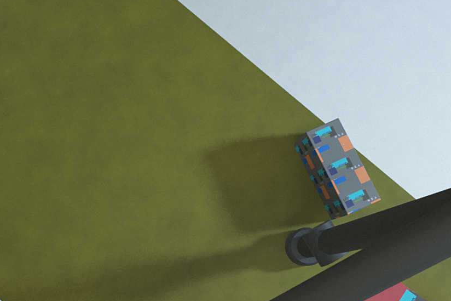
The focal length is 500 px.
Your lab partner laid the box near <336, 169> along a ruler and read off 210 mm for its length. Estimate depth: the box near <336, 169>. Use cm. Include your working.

Real size = 21.0 cm, as given
Edge pixels: (315, 128), (356, 210)
Size in pixels = sqrt((356 - 315)^2 + (210 - 128)^2) = 92 px
Distance = focal length * real size / size in pixels = 500 * 21.0 / 92 = 114.1 cm
